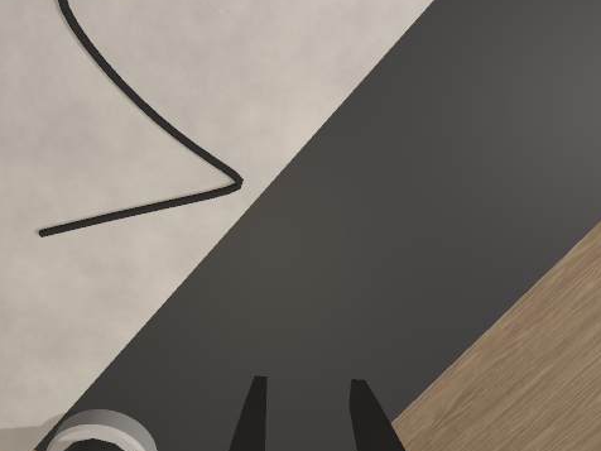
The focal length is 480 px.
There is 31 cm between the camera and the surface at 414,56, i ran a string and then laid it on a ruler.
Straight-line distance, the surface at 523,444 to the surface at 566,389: 21 cm.
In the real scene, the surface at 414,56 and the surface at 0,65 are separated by 27 cm, point to point.
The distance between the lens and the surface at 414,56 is 31 cm.
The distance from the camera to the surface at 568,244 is 36 cm.
